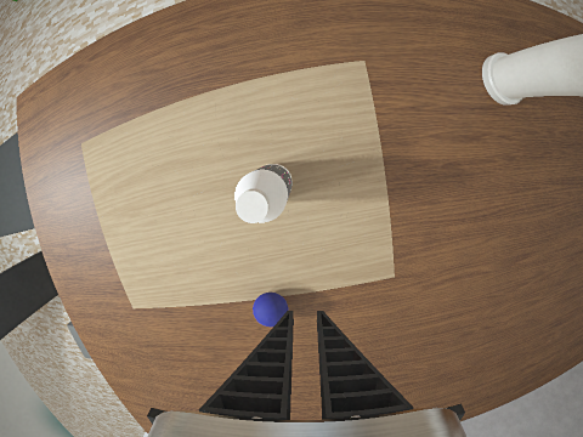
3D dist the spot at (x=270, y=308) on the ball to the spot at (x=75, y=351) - 255.1 centimeters
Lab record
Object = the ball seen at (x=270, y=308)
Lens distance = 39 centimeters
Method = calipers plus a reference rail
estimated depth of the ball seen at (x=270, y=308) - 39 centimeters
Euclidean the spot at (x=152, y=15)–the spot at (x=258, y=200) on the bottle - 39.2 centimeters
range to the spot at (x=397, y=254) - 40.9 centimeters
